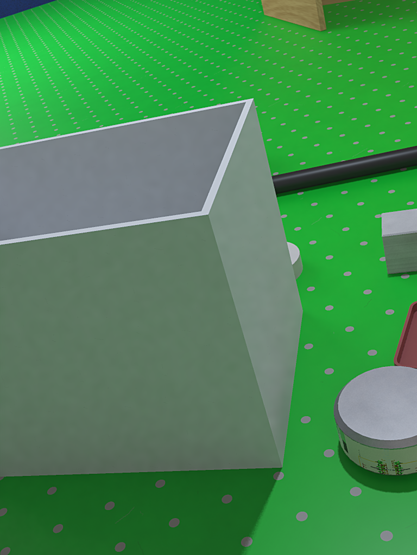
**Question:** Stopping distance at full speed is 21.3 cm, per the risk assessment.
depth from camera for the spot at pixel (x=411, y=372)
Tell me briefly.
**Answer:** It's roughly 53 cm from the lens.

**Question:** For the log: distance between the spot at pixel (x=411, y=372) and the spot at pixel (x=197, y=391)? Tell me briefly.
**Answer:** Around 16.3 cm.

